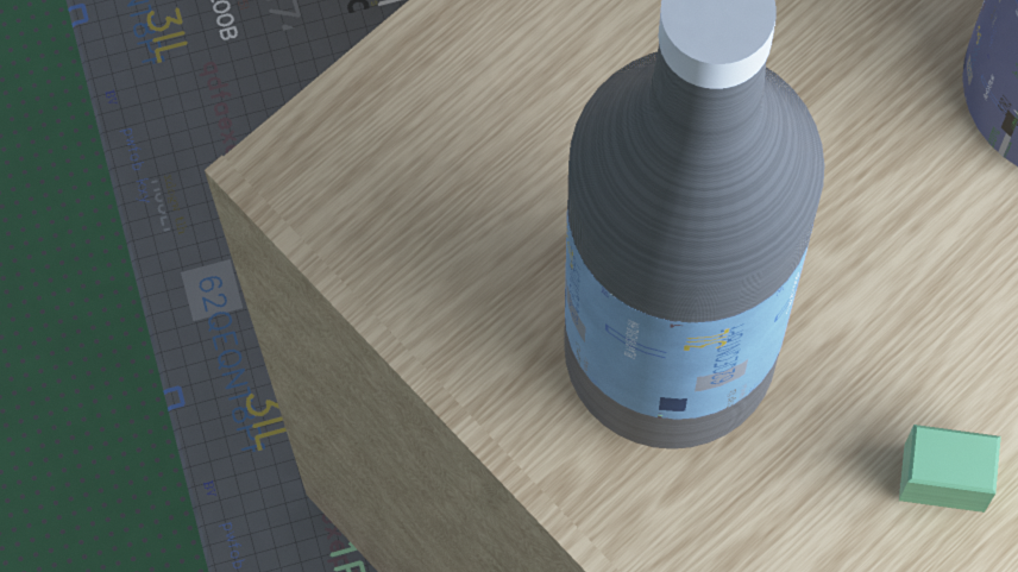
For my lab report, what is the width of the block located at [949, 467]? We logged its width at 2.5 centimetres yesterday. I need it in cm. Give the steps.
Physical size = 2.5 cm, as given
There's nothing to calculate: the width is 2.5 cm.
